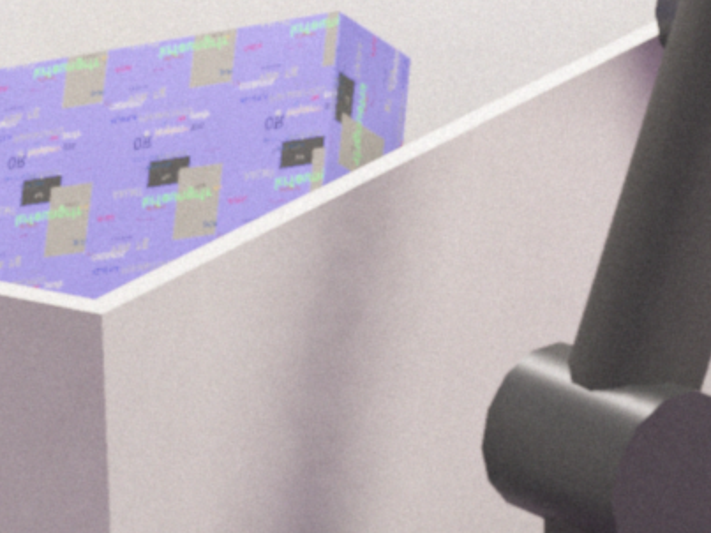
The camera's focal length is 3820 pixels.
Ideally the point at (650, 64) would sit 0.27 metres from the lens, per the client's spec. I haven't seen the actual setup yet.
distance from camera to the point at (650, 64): 1.84 metres
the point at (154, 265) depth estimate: 1.79 metres
